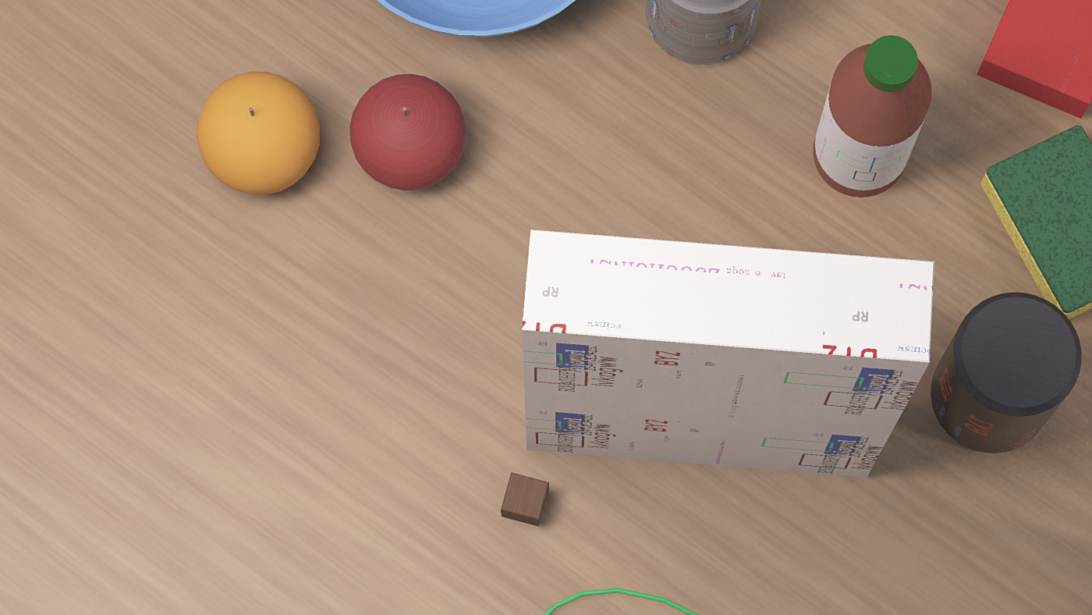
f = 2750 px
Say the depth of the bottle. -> ~1.61 meters.
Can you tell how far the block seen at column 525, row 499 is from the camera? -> ~1.66 meters.
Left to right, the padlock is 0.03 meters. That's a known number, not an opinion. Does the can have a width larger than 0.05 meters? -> Yes.
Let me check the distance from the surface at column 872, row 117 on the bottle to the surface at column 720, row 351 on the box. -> ~0.25 meters.
